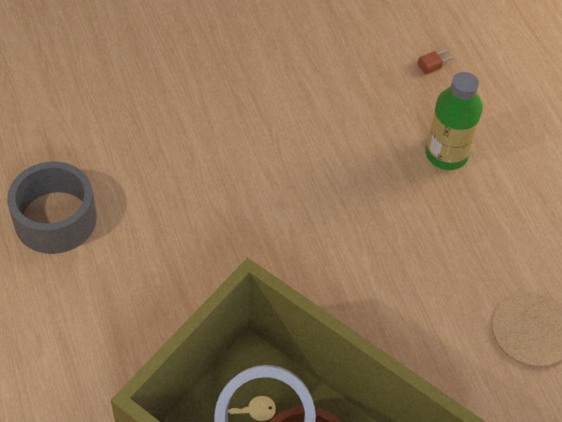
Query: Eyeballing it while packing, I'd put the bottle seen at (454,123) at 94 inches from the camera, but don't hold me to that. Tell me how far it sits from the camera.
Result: roughly 49.8 inches
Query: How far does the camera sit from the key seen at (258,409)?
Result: roughly 45.1 inches
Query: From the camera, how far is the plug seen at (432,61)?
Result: roughly 55.6 inches
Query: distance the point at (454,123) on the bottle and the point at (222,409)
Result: roughly 17.3 inches
